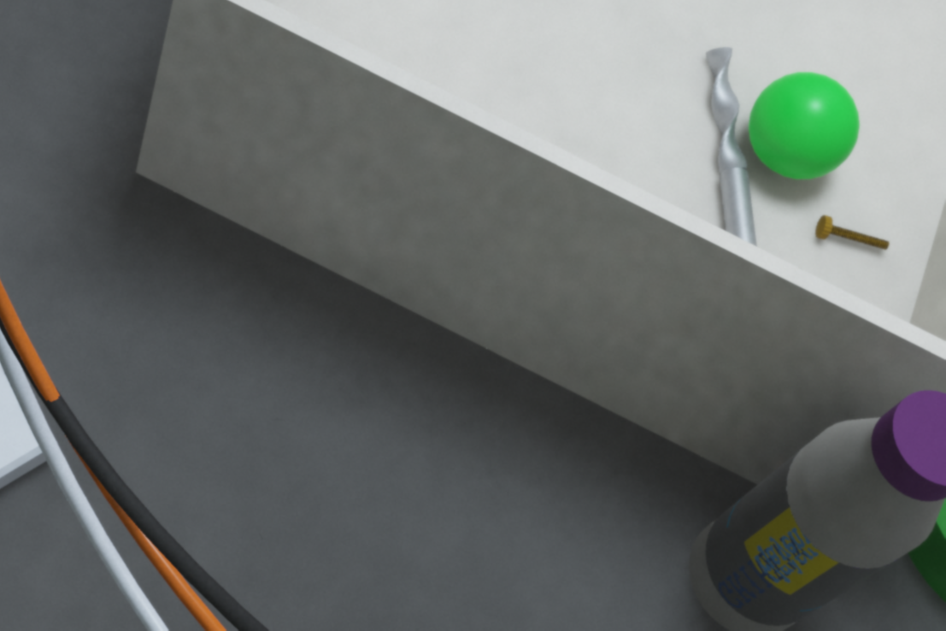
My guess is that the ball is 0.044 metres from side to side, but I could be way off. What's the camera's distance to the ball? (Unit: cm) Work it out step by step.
Actual size ≈ 4.2 cm
Endpoints: (749, 125), (859, 125)
Size in pixels = 859 − 749 = 110 px
Focal length ≈ 1700 px
Distance from the camera = focal length × actual size / size in pixels = 1700 × 4.2 / 110 = 64.9 cm
